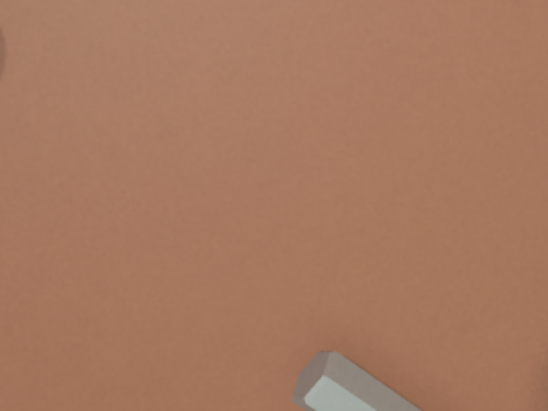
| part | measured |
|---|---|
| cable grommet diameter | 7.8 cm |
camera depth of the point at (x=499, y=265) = 13.8 cm
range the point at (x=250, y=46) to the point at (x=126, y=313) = 3.9 cm
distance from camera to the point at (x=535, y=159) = 13.3 cm
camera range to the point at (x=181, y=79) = 12.7 cm
